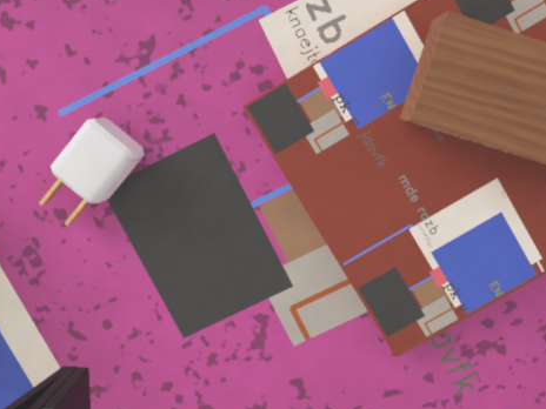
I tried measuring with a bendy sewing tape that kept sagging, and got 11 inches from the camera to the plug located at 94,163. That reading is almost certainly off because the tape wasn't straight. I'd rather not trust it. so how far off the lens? roughly 8.4 inches
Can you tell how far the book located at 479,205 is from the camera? roughly 8.6 inches
